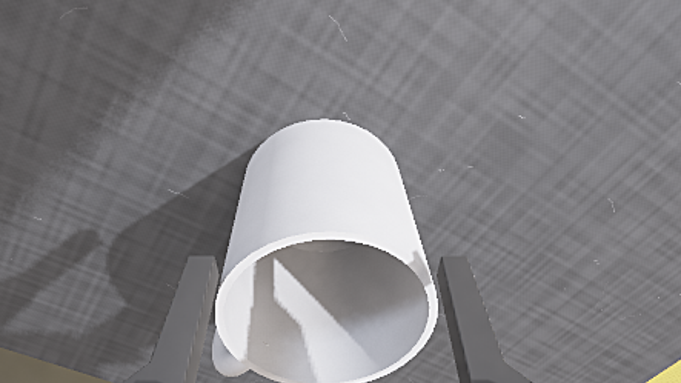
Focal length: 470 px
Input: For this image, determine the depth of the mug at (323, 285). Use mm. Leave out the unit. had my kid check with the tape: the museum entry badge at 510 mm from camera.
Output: 230
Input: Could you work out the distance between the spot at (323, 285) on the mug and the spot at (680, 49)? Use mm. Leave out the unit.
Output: 189
